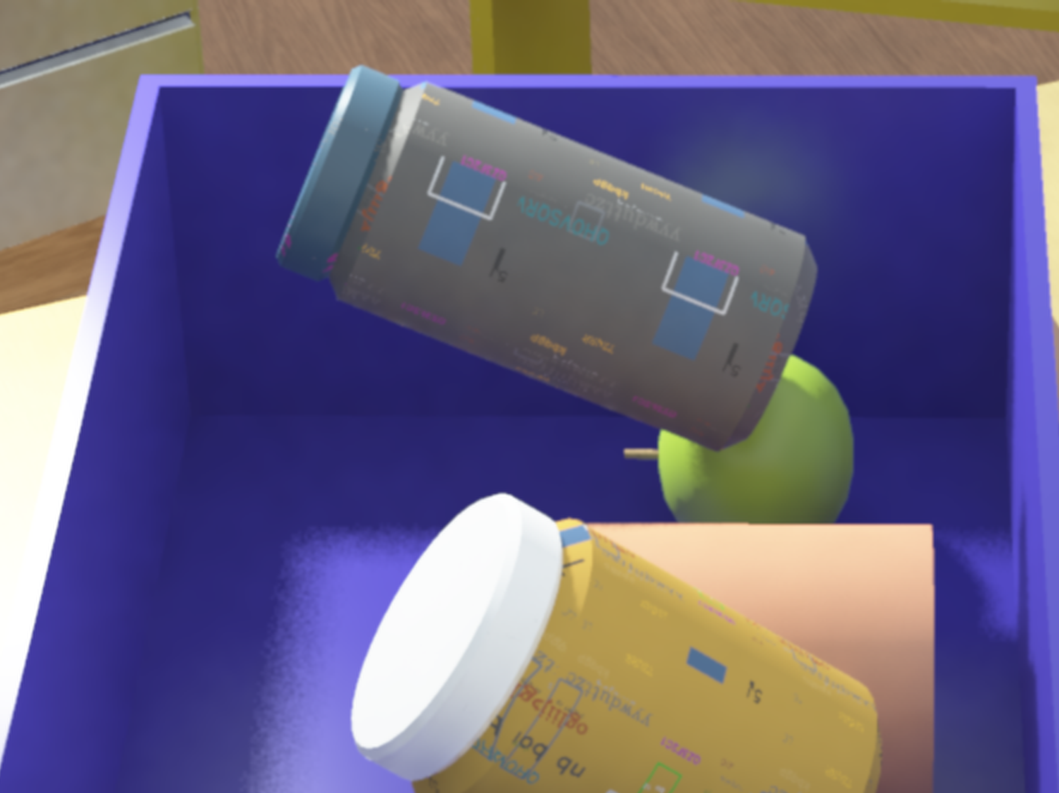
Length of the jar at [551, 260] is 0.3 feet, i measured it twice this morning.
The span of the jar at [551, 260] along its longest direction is 0.3 feet.
